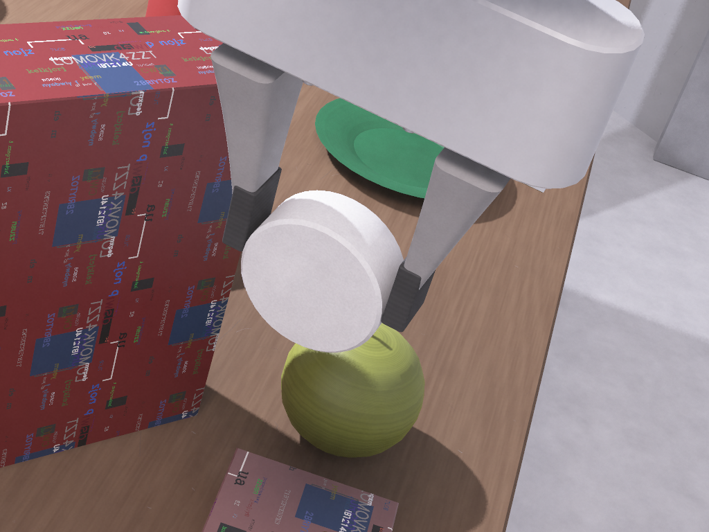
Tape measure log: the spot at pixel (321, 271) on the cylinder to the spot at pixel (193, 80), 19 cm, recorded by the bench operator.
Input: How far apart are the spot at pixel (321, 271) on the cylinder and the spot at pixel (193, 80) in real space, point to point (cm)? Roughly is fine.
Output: Using the given value, 19 cm.
